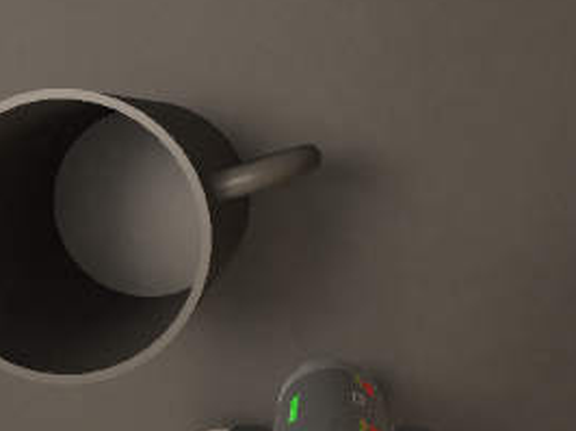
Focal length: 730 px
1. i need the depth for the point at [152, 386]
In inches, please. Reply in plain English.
The depth of the point at [152, 386] is 14 inches.
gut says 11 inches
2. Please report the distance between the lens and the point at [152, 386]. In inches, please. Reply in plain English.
The point at [152, 386] has a depth from the camera of 14 inches.
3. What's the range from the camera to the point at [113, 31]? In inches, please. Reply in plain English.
In camera coordinates, the point at [113, 31] has a depth of 13 inches.
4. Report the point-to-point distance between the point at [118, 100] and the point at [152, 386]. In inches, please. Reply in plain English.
Straight-line distance, the point at [118, 100] to the point at [152, 386]: 7 inches.
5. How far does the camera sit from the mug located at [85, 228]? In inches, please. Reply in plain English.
The distance from the camera to the mug located at [85, 228] is 13 inches.
